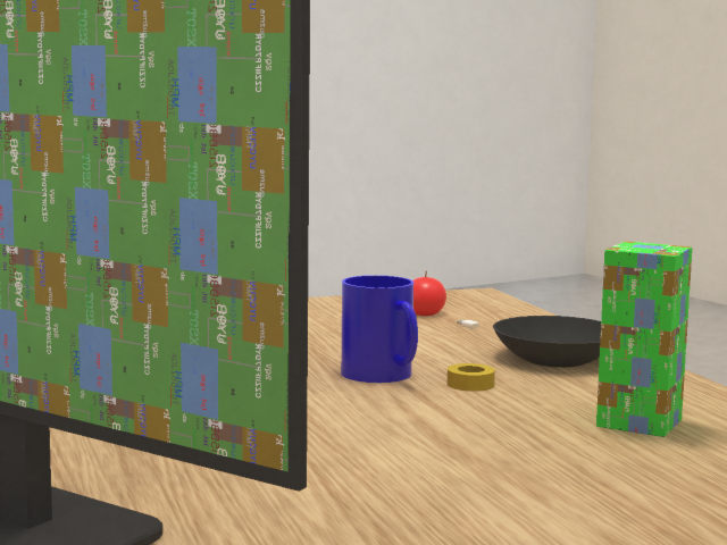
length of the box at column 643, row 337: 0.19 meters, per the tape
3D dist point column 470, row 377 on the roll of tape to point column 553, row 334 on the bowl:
0.25 meters
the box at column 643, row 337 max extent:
0.19 meters
